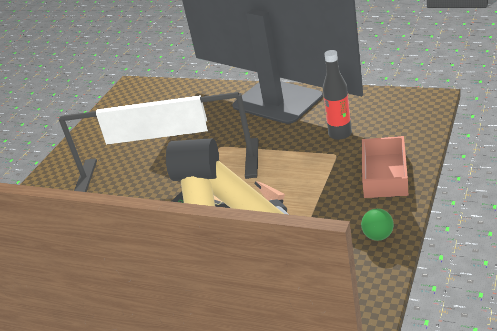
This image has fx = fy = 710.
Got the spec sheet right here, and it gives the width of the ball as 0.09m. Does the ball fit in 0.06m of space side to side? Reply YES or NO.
NO.
